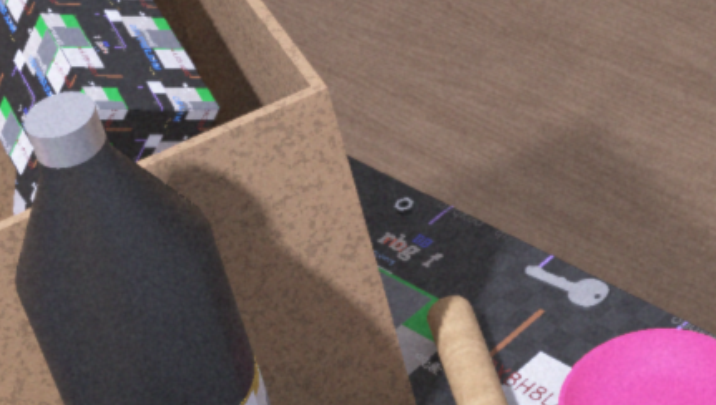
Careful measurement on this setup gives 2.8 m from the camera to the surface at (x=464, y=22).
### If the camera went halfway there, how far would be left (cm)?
140

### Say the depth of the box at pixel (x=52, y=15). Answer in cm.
110.7

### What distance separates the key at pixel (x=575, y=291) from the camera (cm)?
124.1

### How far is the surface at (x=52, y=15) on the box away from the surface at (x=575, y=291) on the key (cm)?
32.6

